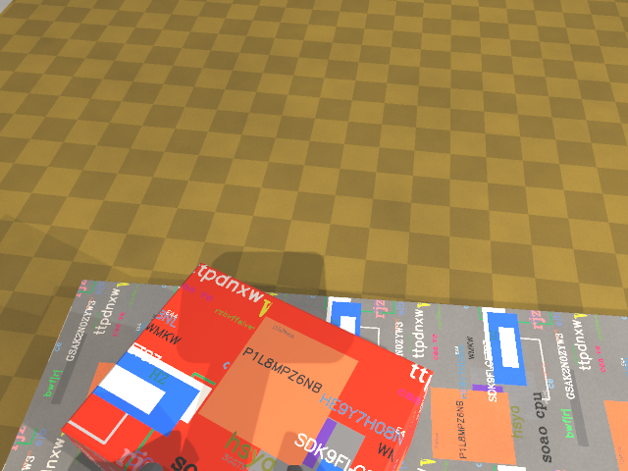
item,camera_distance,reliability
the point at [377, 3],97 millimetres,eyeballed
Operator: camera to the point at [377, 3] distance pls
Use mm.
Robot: 377
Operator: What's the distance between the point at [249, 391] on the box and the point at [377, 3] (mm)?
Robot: 308
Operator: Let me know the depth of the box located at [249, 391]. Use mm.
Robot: 141
